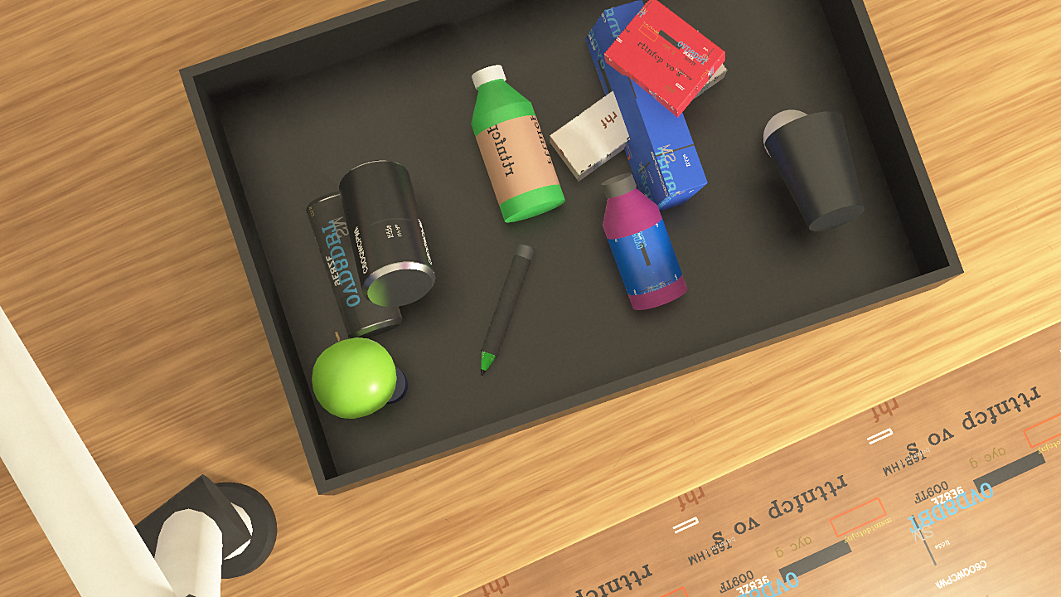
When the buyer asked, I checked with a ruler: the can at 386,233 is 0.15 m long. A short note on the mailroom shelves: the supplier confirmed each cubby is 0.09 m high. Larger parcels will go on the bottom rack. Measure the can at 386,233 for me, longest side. 0.15 m
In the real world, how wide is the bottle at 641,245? about 0.06 m
